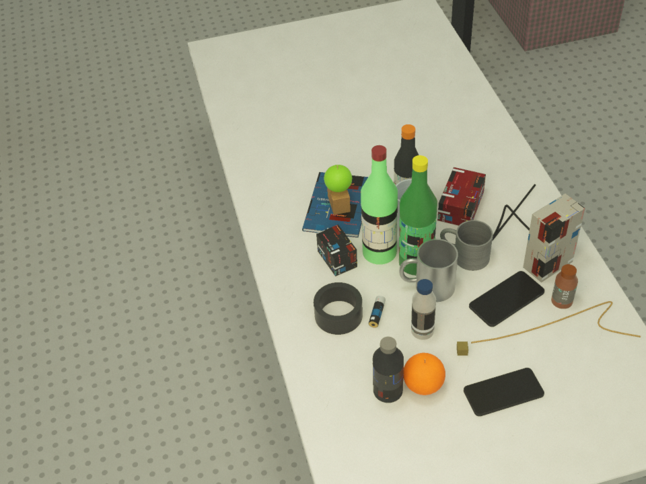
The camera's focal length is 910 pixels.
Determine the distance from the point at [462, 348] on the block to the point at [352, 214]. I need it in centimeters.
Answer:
44
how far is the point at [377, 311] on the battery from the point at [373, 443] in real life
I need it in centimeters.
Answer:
29
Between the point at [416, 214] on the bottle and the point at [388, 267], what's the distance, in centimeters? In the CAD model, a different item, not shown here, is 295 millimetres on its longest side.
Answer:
20
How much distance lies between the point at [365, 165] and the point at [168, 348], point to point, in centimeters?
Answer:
84
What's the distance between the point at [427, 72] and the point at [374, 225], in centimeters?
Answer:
70
